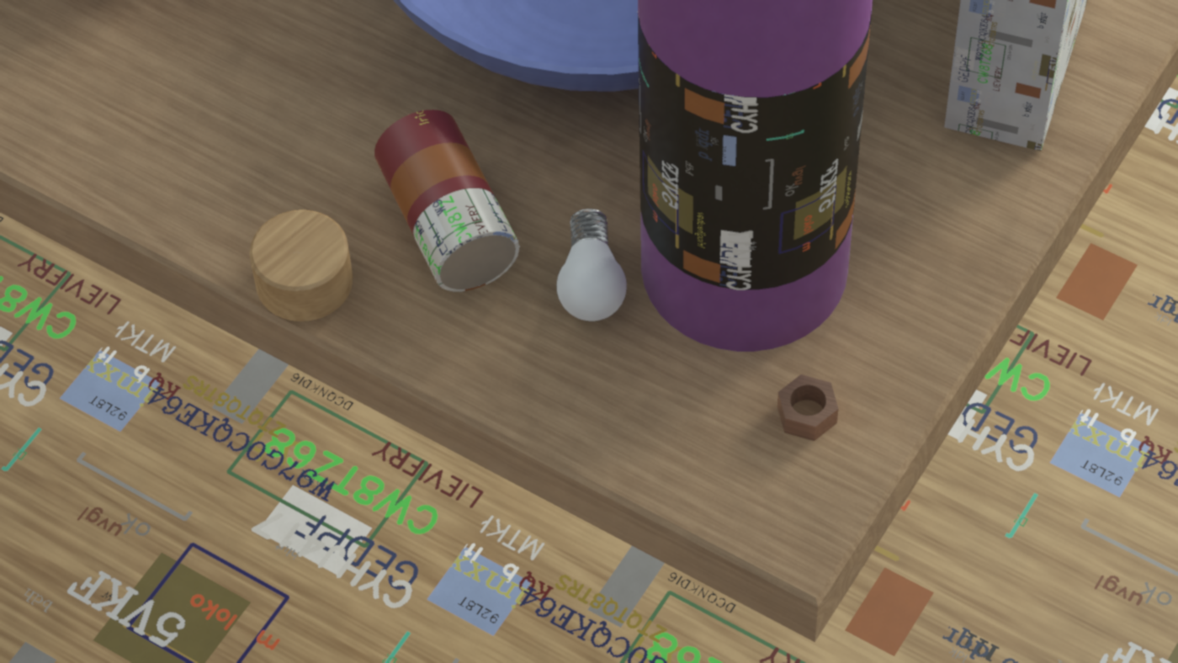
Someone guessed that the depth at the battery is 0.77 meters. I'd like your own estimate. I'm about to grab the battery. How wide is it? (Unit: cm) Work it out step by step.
Depth ≈ 108.4 cm
Opposite edges: (406, 220), (485, 180)
Span in the image = √((485 − 406)² + (220 − 180)²) = 89 px
Focal length ≈ 2990 px
Real span = depth × span in the image / focal length = 108.4 × 89 / 2990 = 3.2 cm
